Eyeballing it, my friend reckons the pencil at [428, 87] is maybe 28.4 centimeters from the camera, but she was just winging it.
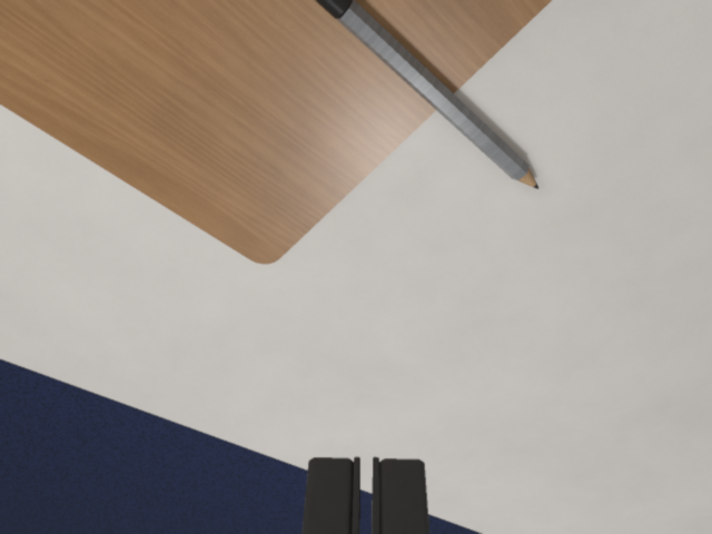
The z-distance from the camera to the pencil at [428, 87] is 22.5 centimeters.
